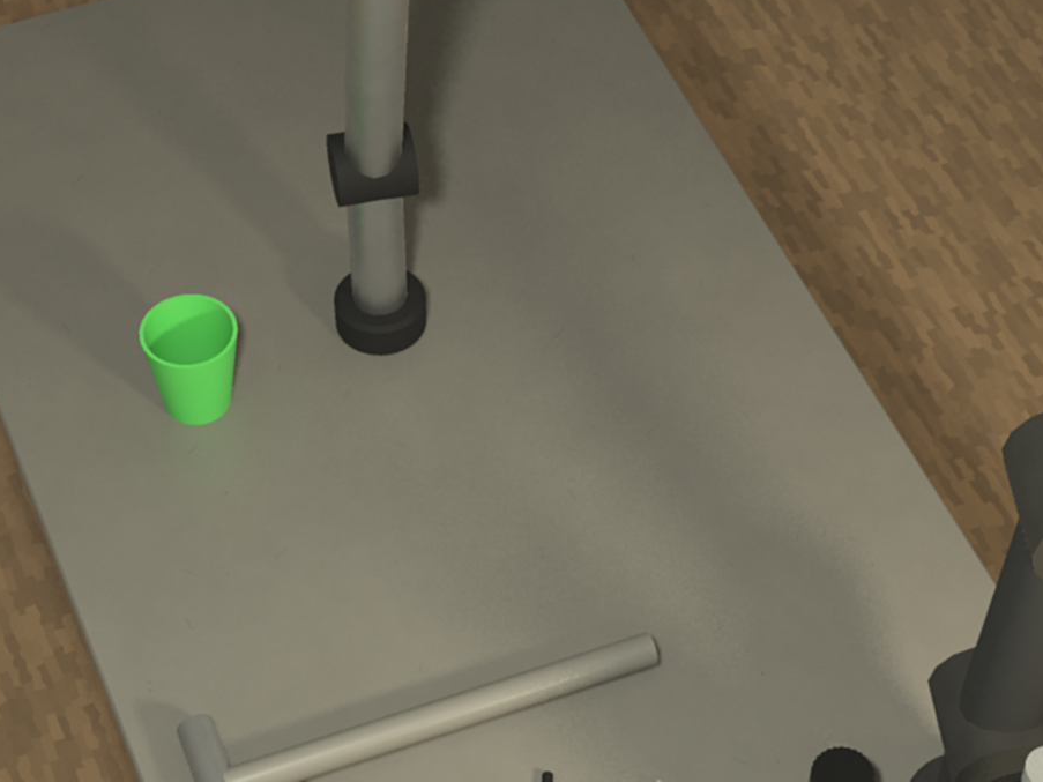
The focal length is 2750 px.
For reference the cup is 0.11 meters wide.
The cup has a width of 0.11 meters.
